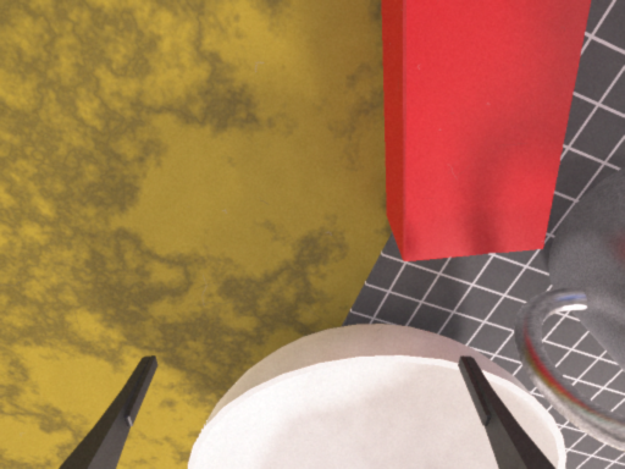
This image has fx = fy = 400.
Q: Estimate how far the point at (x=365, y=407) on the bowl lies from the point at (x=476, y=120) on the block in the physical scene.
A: About 7.2 inches apart.
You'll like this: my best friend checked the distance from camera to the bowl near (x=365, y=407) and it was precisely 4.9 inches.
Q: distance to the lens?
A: 4.9 inches from the camera.
